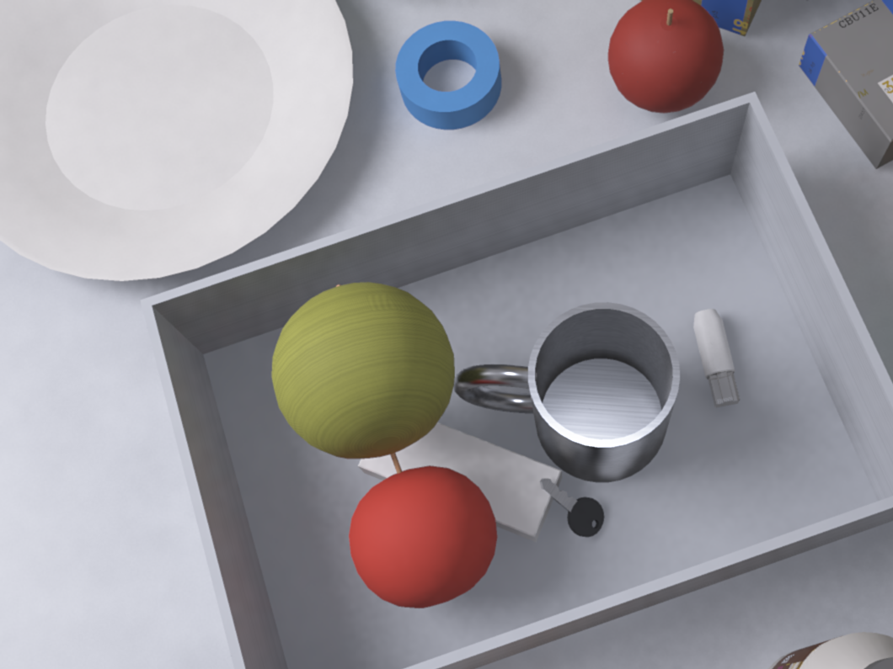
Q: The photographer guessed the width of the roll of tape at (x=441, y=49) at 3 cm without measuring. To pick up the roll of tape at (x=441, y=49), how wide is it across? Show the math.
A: Distance ≈ 59.6 cm
Opposite edges: (397, 82), (499, 68)
Apparent span = sqrt((499 - 397)^2 + (82 - 68)^2) = 103 px
Focal length ≈ 1110 px
Real span = distance * apparent span / focal length = 59.6 * 103 / 1110 = 5.5 cm
